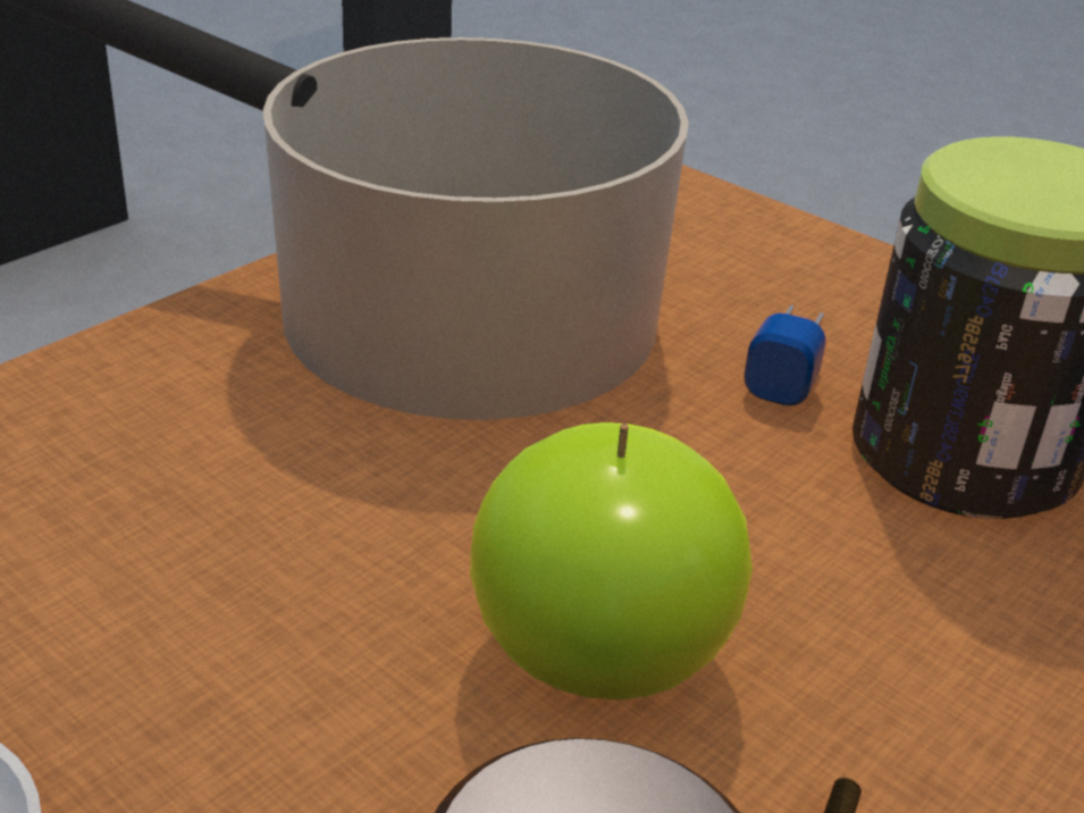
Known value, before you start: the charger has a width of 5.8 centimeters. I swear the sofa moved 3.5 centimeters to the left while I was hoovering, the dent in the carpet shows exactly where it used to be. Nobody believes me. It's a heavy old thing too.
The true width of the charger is 5.8 centimeters.
